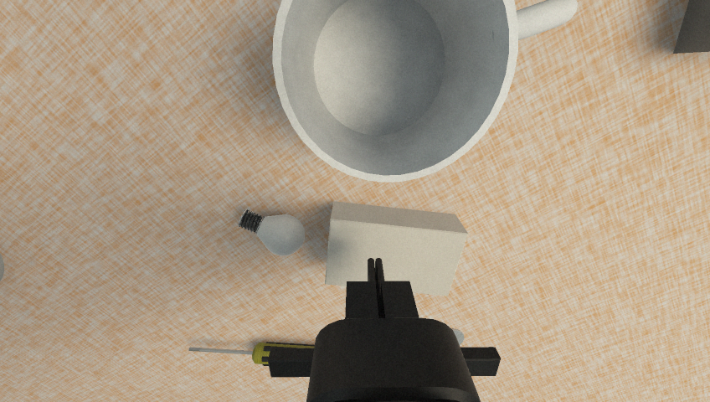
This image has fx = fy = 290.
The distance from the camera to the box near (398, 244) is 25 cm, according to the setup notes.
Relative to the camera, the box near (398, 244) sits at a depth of 25 cm.
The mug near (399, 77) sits 22.5 cm from the camera.
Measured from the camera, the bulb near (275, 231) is 25.1 cm away.
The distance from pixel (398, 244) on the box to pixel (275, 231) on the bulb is 10.8 cm.
